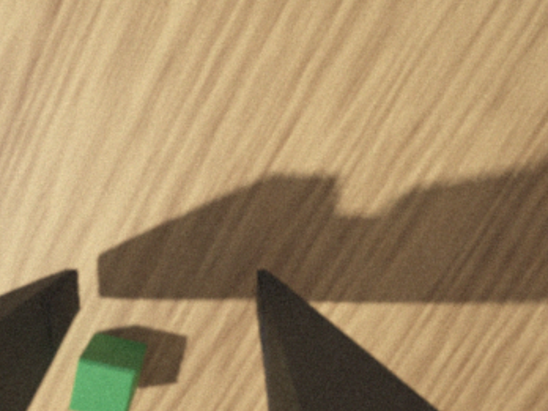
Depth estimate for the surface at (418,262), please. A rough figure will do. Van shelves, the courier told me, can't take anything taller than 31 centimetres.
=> 19 centimetres or so.
